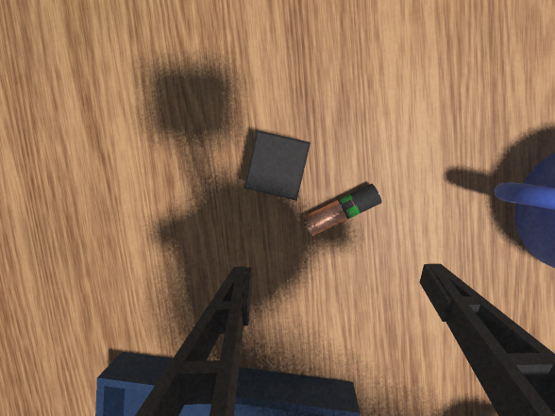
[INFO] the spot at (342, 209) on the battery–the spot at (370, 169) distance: 4 cm.
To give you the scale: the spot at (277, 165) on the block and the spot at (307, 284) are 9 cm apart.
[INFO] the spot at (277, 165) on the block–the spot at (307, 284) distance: 9 cm.
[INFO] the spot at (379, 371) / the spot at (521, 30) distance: 24 cm.
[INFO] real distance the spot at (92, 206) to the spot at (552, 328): 32 cm.
